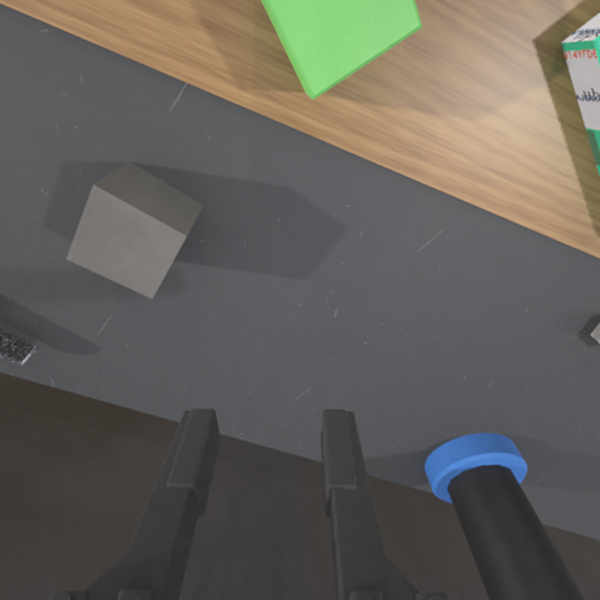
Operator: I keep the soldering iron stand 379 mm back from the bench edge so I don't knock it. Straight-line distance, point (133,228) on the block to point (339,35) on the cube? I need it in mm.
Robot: 109 mm
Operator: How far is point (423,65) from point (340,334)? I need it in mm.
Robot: 161 mm
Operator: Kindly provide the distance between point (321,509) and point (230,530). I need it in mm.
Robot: 160 mm
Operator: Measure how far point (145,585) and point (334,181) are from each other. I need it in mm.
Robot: 175 mm
